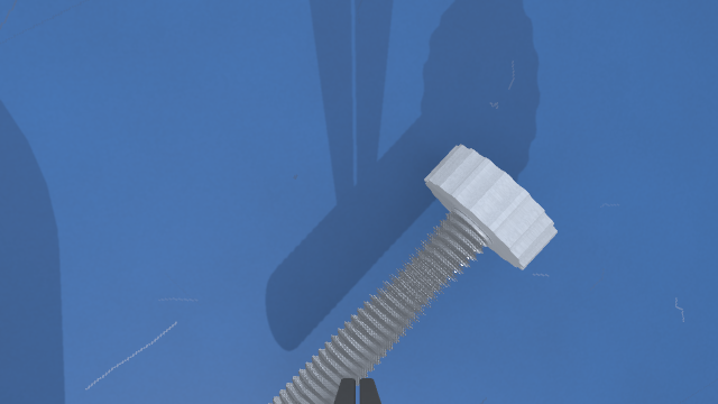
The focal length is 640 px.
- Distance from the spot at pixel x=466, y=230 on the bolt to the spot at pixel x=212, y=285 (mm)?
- 49 millimeters
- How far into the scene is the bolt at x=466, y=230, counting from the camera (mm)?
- 114 millimeters
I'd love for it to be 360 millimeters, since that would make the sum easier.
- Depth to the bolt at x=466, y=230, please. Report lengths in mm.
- 114 millimeters
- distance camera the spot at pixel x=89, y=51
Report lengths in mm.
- 113 millimeters
